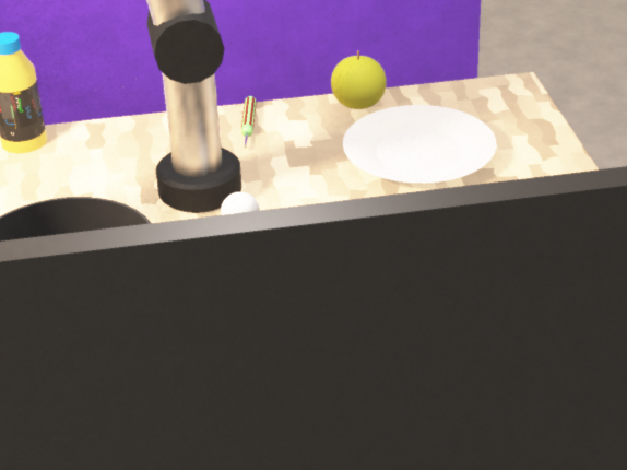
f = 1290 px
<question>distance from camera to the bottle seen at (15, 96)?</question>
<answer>Approx. 56 inches</answer>
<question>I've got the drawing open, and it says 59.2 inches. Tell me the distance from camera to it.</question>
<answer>59.2 inches</answer>
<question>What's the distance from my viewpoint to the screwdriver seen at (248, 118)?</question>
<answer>Approx. 61.8 inches</answer>
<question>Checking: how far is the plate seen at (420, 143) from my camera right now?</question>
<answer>Approx. 60.1 inches</answer>
